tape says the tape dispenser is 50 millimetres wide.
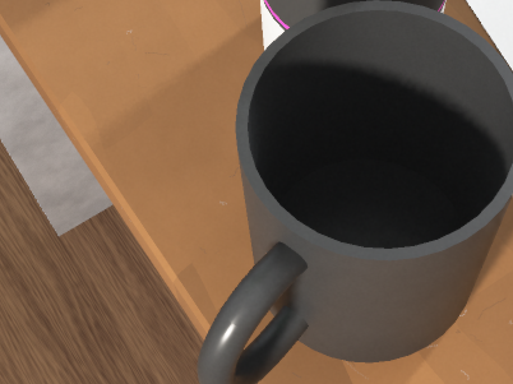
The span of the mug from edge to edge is 63 millimetres.
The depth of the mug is 338 millimetres.
